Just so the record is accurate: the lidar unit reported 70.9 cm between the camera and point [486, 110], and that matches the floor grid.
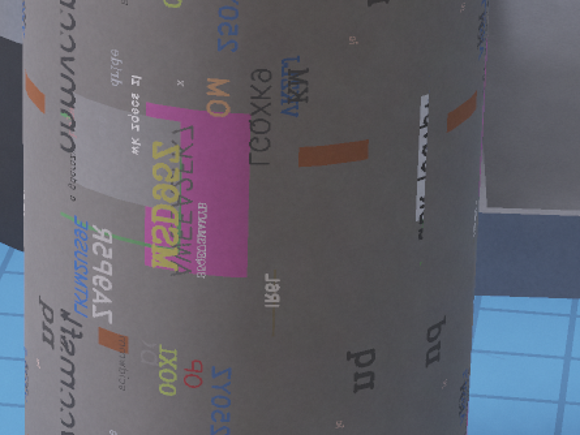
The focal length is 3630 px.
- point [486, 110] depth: 70.9 cm
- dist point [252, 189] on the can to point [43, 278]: 4.1 cm
